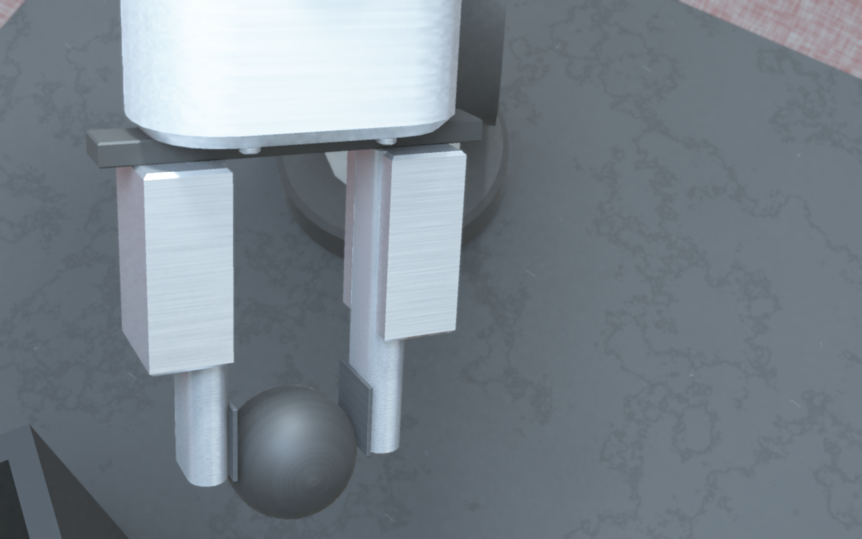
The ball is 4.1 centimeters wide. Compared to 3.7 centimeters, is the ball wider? yes
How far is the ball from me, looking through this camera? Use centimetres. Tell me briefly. 40.5 centimeters.
